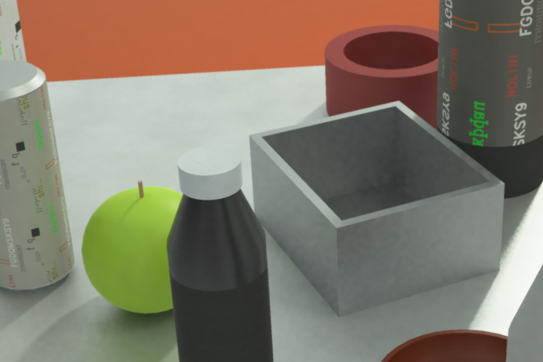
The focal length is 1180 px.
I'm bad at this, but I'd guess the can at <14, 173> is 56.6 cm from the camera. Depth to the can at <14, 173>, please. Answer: Approx. 68.3 cm.
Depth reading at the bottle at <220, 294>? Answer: Approx. 56.3 cm.
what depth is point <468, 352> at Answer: Approx. 62.4 cm.
